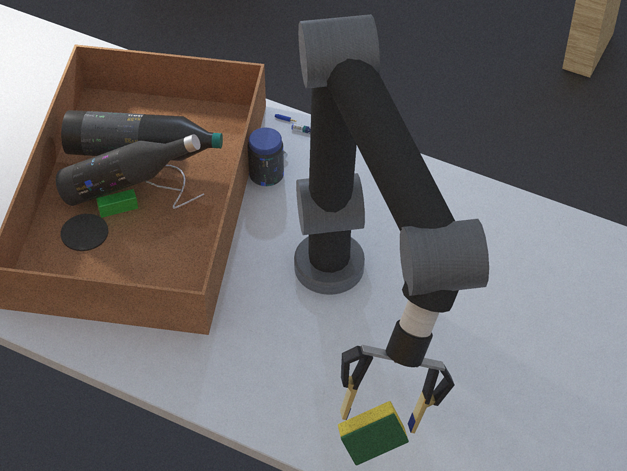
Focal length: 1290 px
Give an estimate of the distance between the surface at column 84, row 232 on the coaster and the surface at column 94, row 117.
About 0.8 ft.
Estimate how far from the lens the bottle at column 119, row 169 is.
I'd say 8 ft.
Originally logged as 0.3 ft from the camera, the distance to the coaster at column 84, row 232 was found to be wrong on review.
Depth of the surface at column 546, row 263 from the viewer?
That's 8.1 ft.
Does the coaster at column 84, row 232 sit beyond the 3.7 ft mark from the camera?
yes
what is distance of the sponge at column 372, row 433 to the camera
Depth: 6.5 ft.
